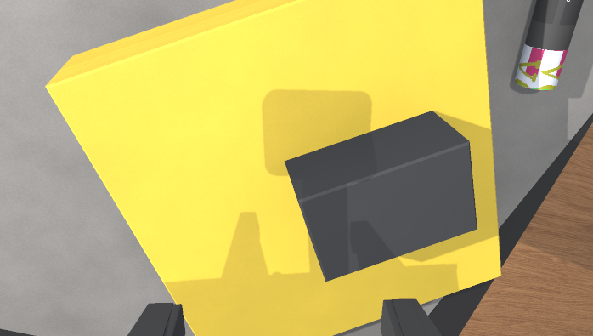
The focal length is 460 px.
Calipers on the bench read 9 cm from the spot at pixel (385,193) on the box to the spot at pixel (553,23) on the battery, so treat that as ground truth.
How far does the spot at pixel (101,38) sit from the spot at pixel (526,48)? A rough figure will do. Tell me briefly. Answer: 15 cm
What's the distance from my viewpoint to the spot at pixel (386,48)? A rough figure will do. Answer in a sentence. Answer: It's 13 cm away.
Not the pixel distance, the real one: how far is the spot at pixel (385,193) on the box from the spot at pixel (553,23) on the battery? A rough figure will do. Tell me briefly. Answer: Straight line: 9 cm.
